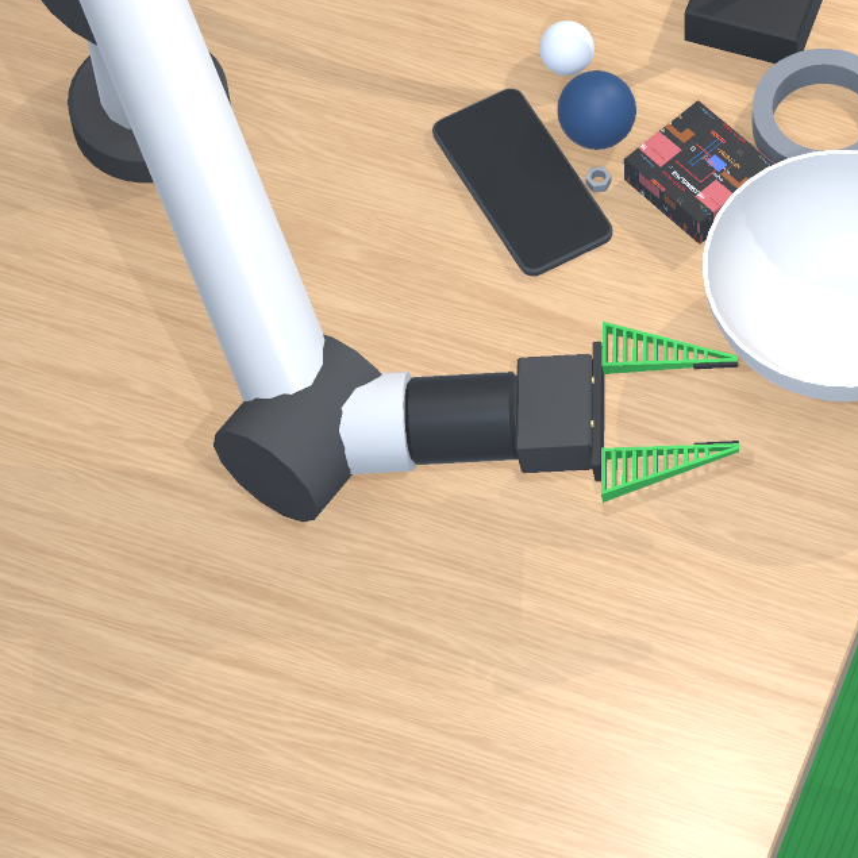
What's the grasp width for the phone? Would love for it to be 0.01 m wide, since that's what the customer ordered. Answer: 0.07 m.
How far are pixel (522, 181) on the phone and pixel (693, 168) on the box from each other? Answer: 0.12 m.
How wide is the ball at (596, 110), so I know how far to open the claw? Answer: 0.05 m.
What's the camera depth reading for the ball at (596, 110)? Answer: 2.86 m.
